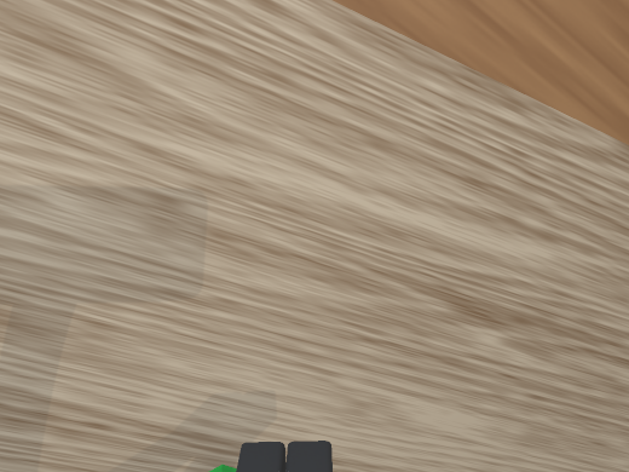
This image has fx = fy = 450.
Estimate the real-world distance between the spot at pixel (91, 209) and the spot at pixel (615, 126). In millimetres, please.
164 mm
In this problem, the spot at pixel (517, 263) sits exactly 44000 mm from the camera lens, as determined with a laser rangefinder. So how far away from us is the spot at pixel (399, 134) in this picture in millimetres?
136 mm
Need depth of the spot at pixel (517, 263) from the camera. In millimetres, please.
Roughly 158 mm. The 44000 mm figure must have the wrong number or unit.
